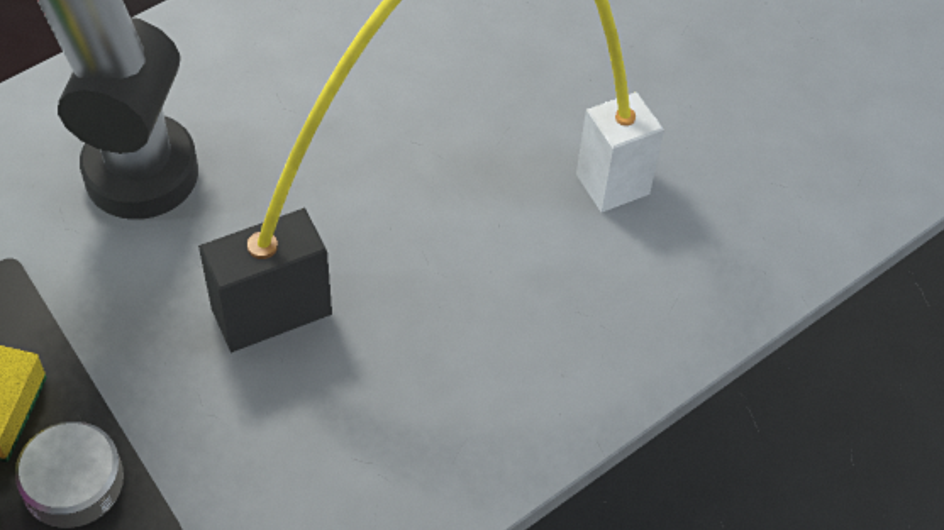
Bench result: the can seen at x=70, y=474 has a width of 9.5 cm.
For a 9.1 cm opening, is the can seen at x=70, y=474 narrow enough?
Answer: no
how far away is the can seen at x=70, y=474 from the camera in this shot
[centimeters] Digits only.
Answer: 136.1
